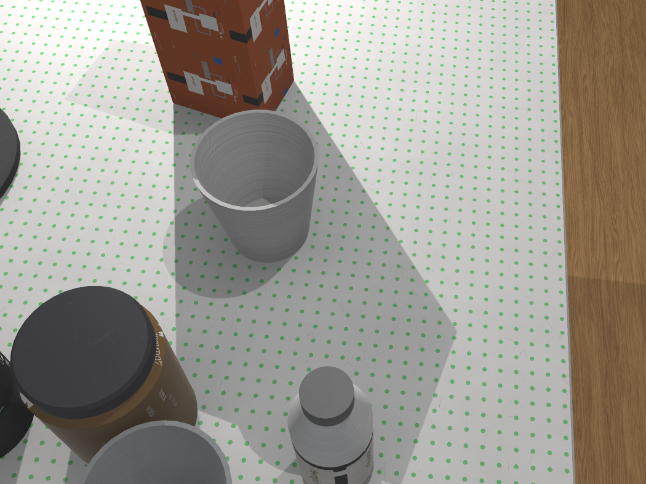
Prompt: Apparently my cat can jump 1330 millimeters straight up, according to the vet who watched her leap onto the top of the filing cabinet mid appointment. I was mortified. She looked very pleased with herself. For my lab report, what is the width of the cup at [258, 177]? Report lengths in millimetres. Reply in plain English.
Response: Somewhere near 88 millimeters.

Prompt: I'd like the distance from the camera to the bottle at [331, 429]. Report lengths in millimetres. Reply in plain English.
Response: 440 millimeters.

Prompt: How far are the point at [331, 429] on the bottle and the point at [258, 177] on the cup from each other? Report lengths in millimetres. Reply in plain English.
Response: About 267 millimeters apart.

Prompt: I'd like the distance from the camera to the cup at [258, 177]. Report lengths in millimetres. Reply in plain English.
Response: The camera is 643 millimeters from the cup at [258, 177].

